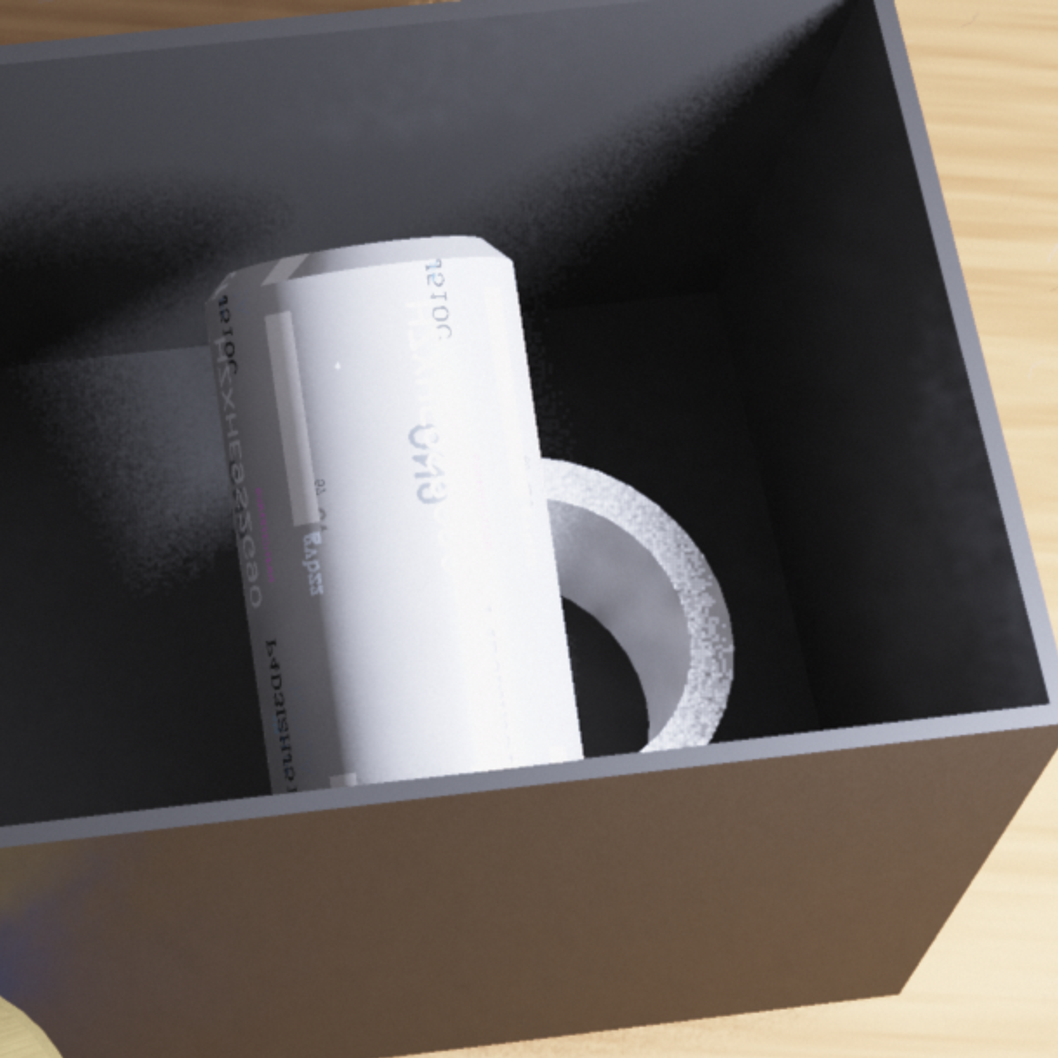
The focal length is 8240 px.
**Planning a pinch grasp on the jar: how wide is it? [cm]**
7

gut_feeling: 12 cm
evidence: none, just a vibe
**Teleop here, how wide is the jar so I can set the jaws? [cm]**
7

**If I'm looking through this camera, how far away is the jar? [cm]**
193

